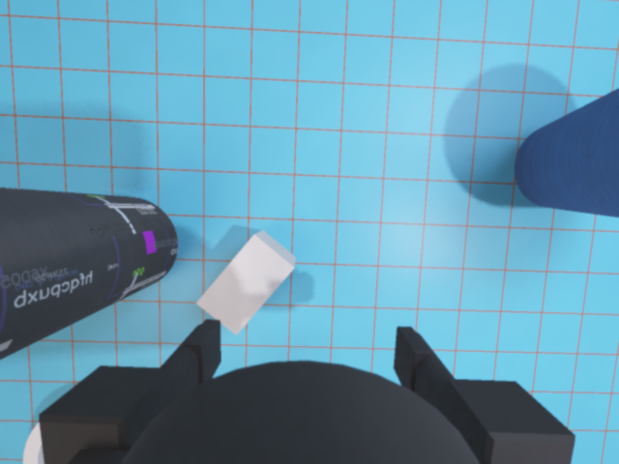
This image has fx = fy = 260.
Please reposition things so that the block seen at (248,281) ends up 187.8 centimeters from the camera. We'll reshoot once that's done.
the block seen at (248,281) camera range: 15.9 centimeters
